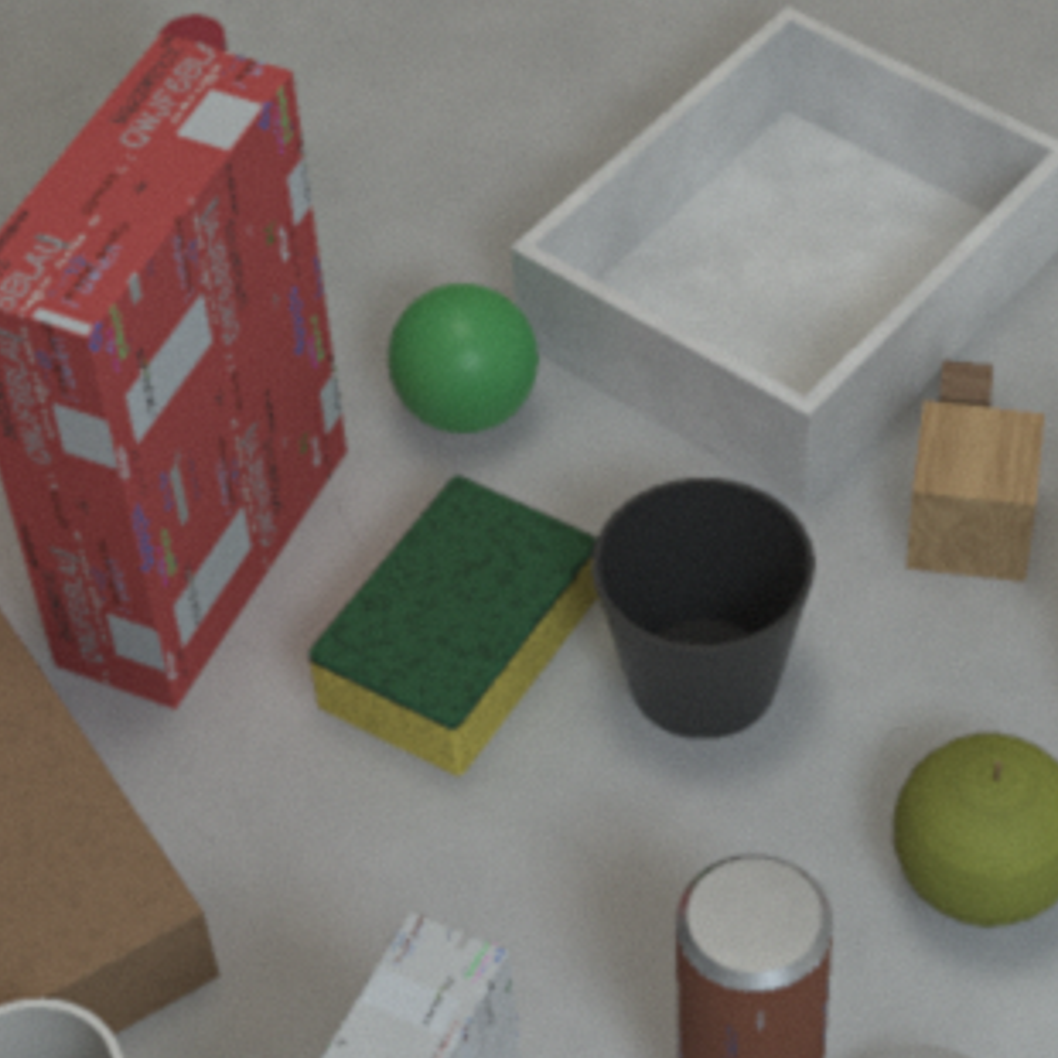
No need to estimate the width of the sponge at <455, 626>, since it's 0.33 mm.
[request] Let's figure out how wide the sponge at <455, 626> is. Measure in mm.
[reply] Roughly 80 mm. The 0.33 mm figure must have the wrong number or unit.
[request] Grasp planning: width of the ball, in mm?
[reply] About 65 mm.
